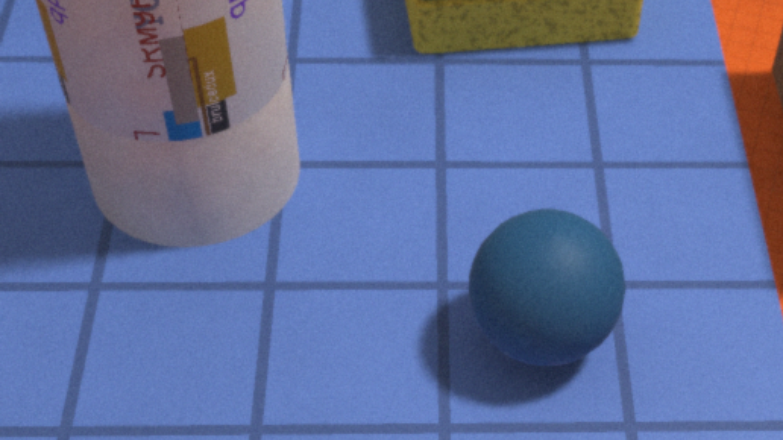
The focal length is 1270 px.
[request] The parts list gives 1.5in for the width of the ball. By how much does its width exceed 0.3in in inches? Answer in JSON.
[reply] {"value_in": 1.2}
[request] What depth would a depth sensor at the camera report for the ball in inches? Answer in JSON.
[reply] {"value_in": 11.9}
